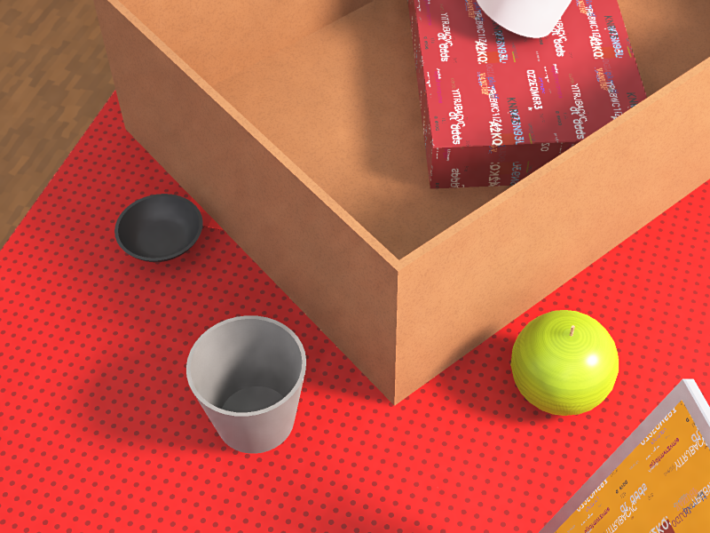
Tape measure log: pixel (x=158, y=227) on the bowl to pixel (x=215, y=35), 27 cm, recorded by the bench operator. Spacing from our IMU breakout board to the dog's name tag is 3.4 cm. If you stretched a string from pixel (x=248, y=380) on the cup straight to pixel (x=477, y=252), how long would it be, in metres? 0.28
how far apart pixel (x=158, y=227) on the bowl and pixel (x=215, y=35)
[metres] 0.27
